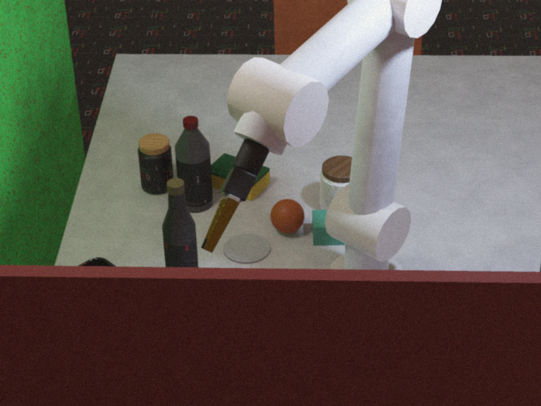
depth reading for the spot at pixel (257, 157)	1.8 m
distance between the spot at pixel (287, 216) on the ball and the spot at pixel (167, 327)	1 m
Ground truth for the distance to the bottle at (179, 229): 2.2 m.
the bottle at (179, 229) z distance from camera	2.2 m
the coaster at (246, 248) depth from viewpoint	2.4 m
